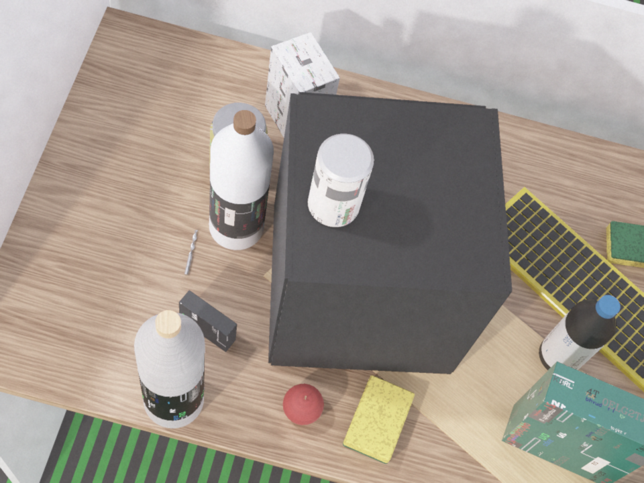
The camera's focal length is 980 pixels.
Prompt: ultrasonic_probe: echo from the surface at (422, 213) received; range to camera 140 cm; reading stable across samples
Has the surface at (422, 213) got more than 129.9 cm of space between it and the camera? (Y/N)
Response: Y

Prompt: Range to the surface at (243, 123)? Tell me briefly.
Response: The depth is 144.4 cm.

